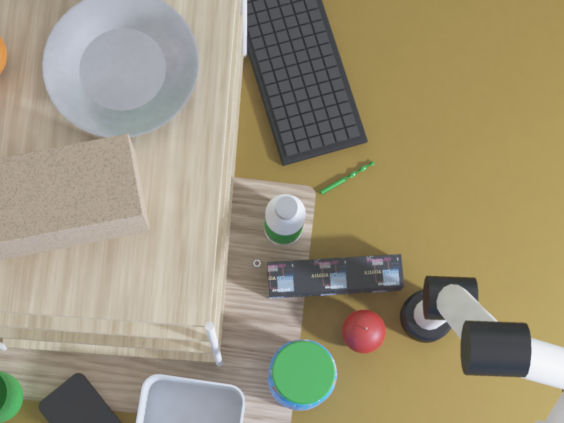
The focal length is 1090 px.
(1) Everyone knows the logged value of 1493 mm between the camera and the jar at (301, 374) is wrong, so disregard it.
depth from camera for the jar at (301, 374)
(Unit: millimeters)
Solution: 1422
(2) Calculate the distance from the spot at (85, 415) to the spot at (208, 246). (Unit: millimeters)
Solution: 504
